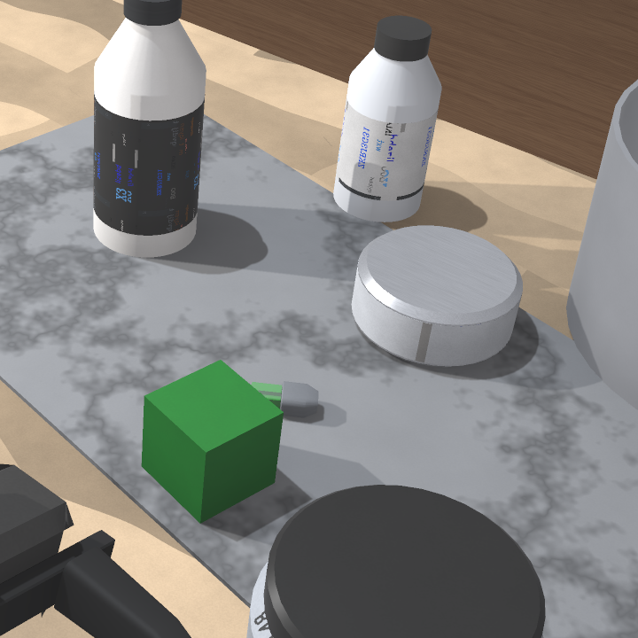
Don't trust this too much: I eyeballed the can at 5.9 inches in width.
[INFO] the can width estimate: 3.3 inches.
